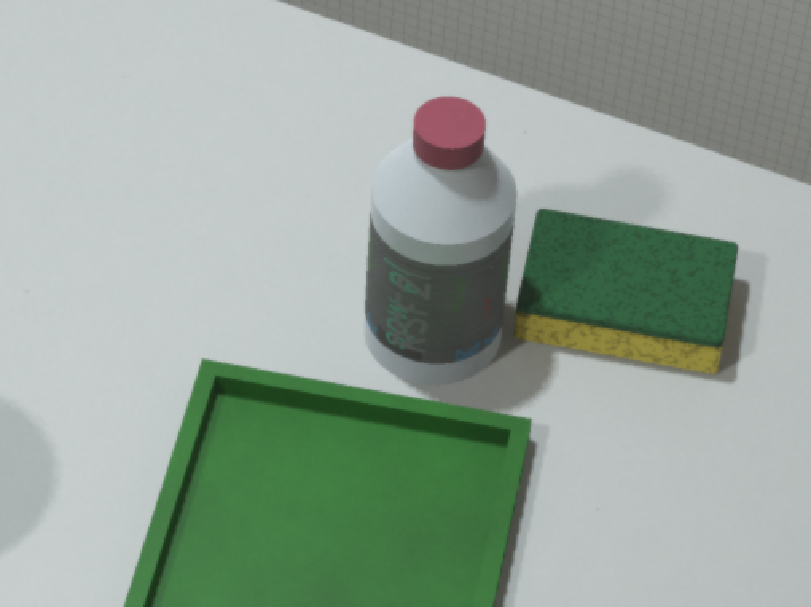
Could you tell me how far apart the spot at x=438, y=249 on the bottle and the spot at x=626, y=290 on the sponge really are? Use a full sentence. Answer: The direct distance between the spot at x=438, y=249 on the bottle and the spot at x=626, y=290 on the sponge works out to 11.6 cm.
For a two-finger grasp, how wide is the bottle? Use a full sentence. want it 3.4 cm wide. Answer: The bottle has a width of 6 cm.
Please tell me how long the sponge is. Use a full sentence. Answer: The overall length of the sponge works out to 9.2 cm.
